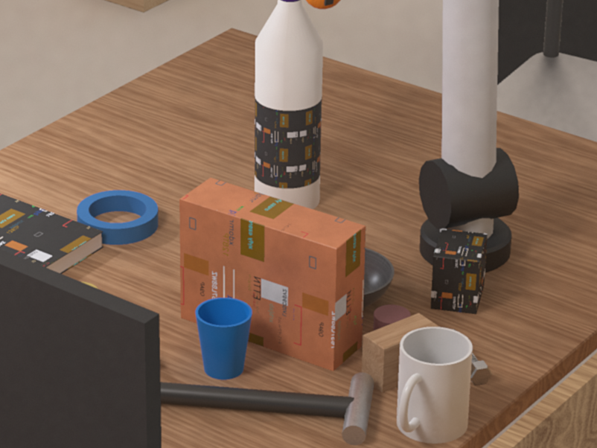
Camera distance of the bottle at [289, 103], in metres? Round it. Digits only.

2.9

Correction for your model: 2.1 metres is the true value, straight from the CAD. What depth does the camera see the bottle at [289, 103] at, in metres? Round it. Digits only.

2.1

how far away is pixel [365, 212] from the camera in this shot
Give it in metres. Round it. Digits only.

2.2

